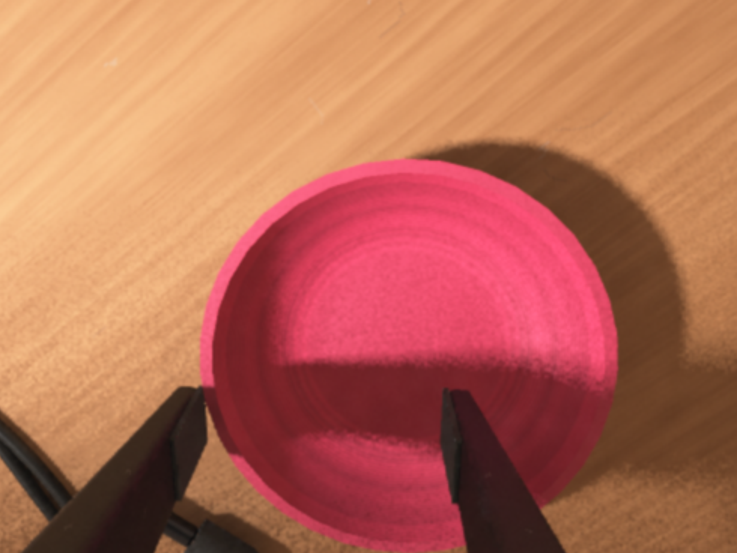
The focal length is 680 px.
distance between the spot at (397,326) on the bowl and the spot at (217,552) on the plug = 8 cm.
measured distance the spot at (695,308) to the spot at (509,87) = 8 cm.
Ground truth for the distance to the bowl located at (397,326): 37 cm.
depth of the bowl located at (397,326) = 37 cm.
